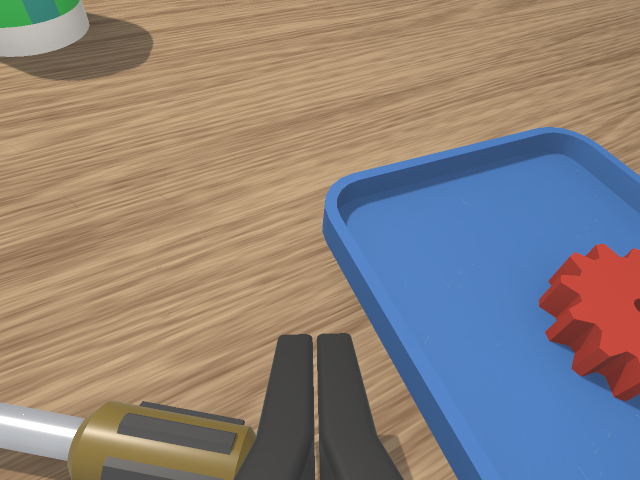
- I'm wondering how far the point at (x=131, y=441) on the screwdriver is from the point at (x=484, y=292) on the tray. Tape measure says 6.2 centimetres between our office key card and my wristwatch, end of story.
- 11.3 centimetres.
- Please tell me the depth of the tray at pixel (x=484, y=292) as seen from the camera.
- 14.2 centimetres.
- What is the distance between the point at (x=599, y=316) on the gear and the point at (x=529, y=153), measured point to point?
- 9.7 centimetres.
